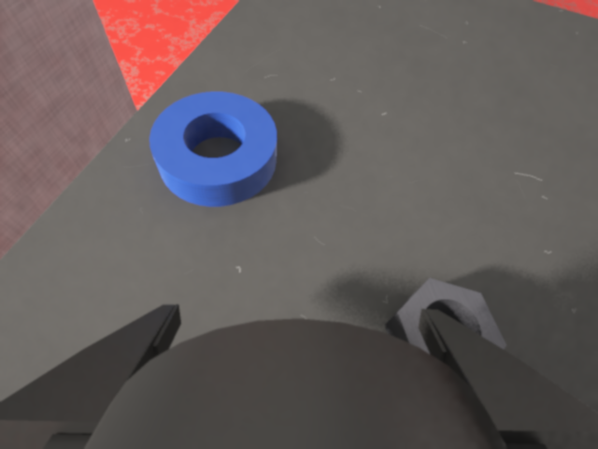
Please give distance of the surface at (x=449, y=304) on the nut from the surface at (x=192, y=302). ~11.4 cm.
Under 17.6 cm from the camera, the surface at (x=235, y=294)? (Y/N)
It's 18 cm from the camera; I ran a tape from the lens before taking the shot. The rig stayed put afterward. N.
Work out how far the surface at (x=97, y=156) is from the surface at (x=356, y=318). ~17.3 cm.
